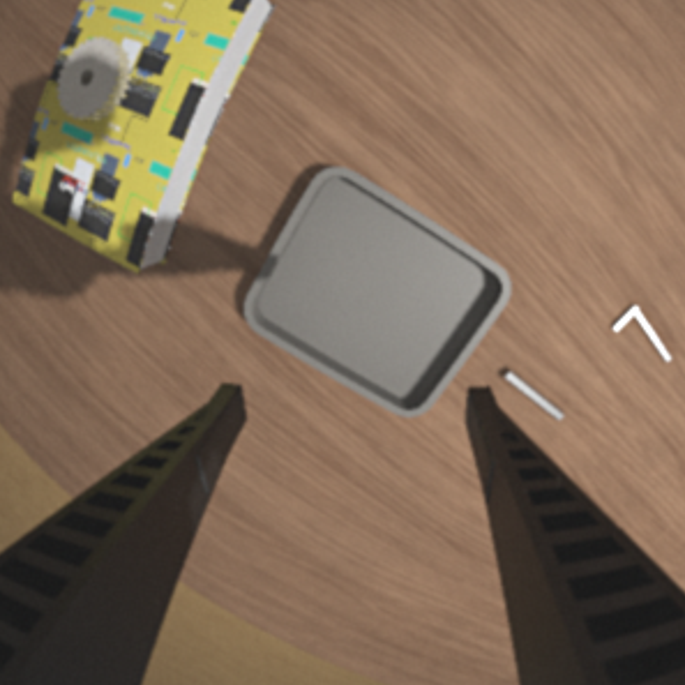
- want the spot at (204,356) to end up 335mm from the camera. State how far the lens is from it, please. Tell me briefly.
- About 293mm.
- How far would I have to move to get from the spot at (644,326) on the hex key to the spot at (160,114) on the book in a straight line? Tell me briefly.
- That's roughly 335mm.
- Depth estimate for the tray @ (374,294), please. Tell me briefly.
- The tray @ (374,294) sits about 262mm away.
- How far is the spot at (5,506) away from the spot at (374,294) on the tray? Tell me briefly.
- I get 2098mm.
